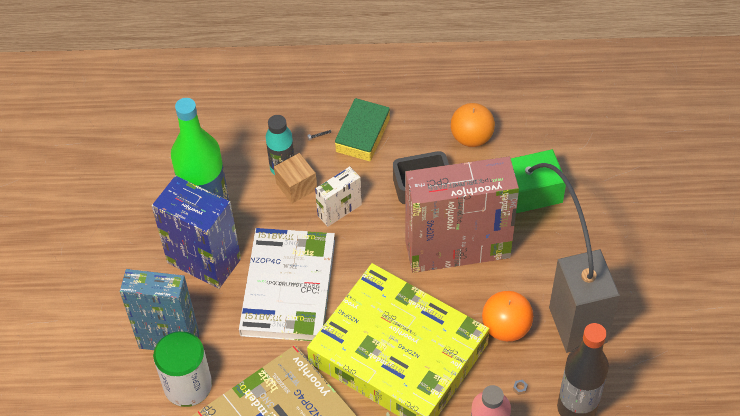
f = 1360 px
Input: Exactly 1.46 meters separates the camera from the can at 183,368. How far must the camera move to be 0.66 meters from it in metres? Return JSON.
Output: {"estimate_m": 0.8}
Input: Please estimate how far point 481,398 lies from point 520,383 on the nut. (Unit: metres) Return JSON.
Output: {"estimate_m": 0.11}
